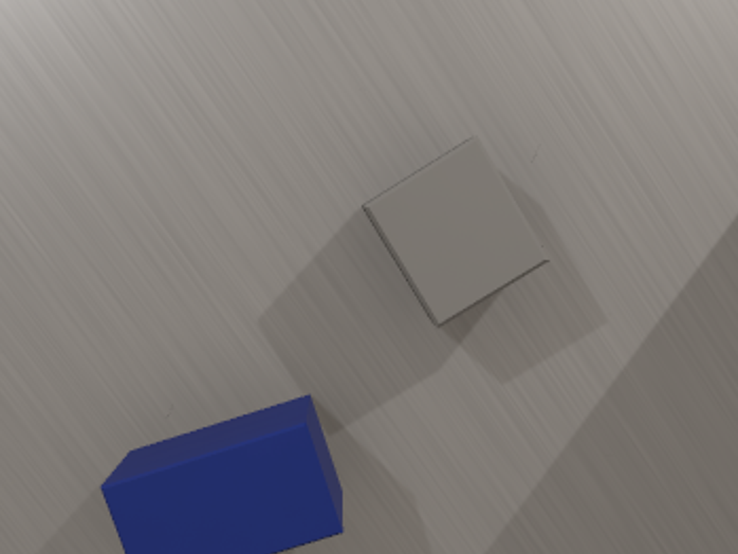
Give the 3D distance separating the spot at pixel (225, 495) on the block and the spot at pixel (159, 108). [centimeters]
13.5

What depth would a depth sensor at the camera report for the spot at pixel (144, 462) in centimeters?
31.3

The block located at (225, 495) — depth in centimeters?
29.7

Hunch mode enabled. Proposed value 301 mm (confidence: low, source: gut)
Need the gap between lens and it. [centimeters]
29.7

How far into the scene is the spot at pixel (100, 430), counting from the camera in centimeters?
34.1

